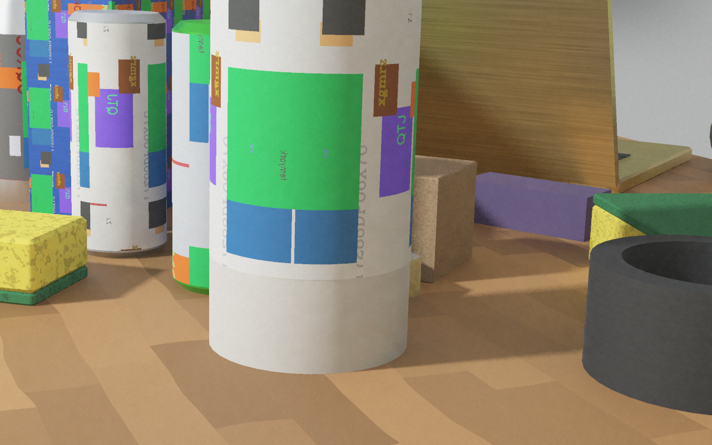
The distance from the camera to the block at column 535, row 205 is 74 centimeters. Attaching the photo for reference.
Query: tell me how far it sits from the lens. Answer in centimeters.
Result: 74 centimeters.
